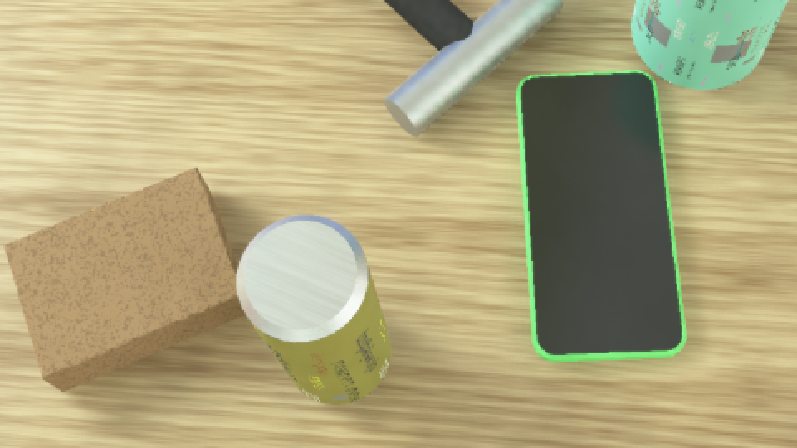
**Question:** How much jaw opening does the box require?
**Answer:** around 10.4 cm

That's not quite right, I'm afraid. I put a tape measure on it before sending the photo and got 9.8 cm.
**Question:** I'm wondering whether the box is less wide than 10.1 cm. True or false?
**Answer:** true

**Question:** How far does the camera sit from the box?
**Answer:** around 54.6 cm

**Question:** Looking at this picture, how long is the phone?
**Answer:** around 14.6 cm

